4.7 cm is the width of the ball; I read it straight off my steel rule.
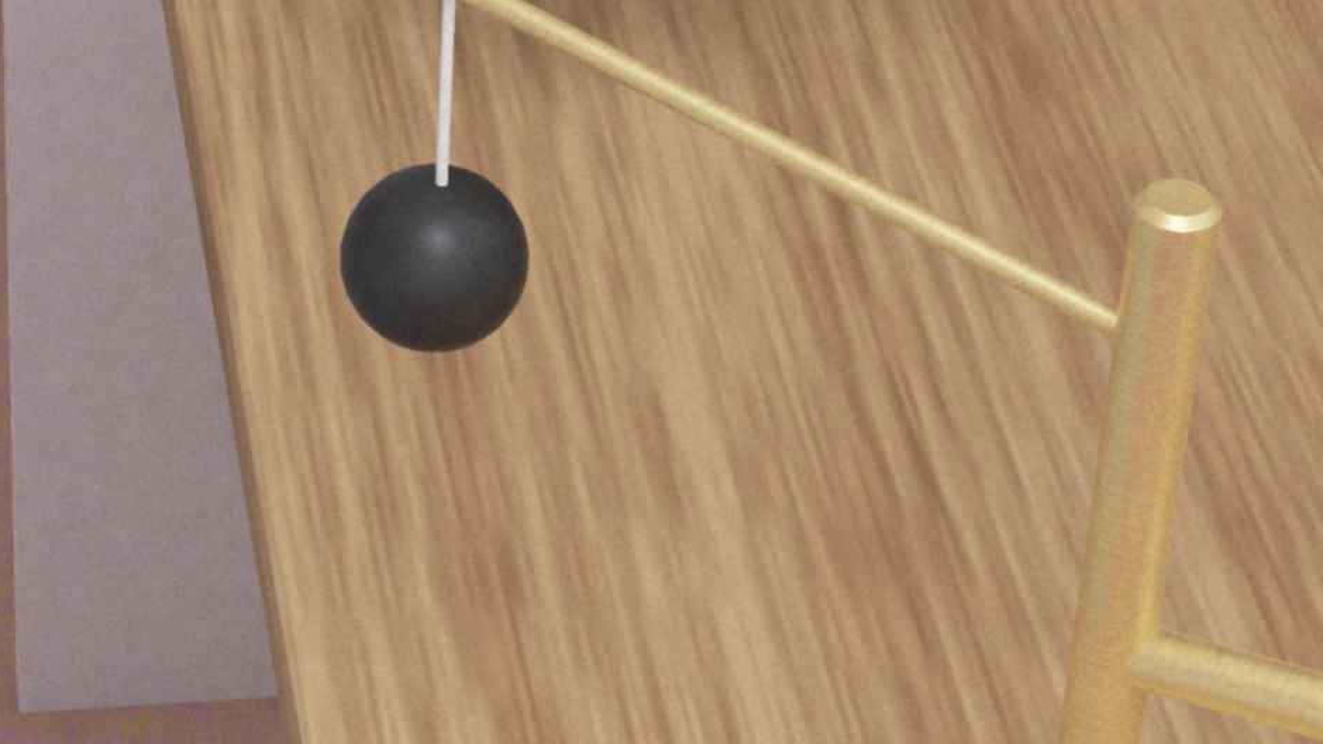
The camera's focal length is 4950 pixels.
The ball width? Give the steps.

True size ~ 4.7 cm (as stated)
No estimate is needed, so the answer is 4.7 cm.
